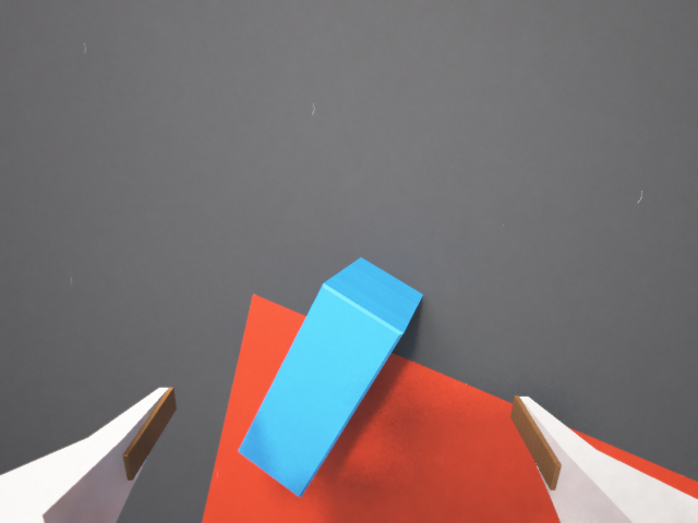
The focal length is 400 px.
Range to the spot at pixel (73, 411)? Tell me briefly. Maybe 310 mm.
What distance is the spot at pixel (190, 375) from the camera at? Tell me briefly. 264 mm or so.
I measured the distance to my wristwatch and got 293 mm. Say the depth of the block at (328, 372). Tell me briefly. 166 mm from the camera.
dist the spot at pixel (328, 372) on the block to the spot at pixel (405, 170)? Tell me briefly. Around 100 mm.
